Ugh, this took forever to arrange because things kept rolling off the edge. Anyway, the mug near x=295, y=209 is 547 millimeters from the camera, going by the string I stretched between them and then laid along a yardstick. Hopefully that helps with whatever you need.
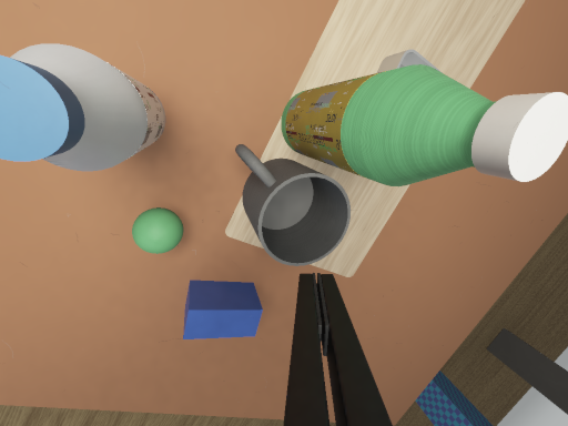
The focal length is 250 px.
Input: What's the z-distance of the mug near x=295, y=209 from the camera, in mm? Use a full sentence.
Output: Relative to the camera, the mug near x=295, y=209 sits at a depth of 547 millimeters.
